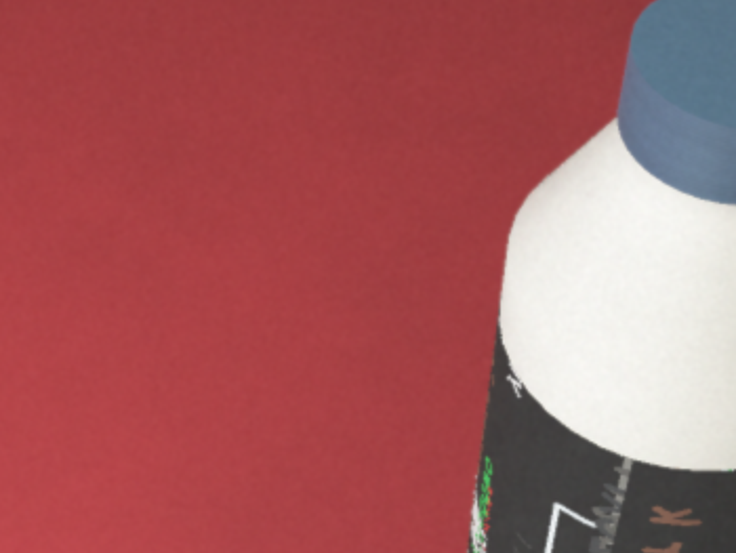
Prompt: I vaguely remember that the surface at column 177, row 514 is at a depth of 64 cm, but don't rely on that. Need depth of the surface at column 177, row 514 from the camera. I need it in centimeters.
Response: Roughly 59 cm.

